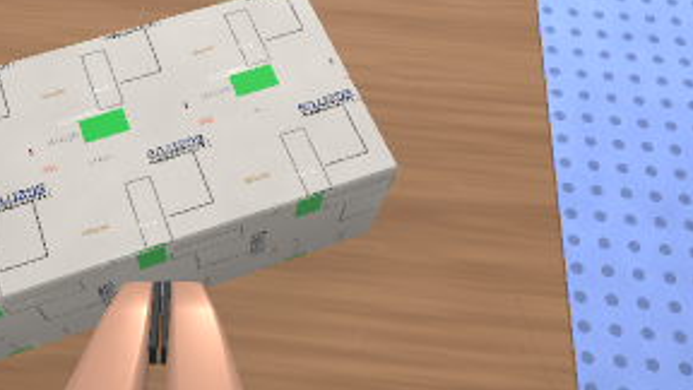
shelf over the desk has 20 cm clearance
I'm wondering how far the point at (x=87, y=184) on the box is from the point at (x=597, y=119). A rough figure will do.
101 cm or so.
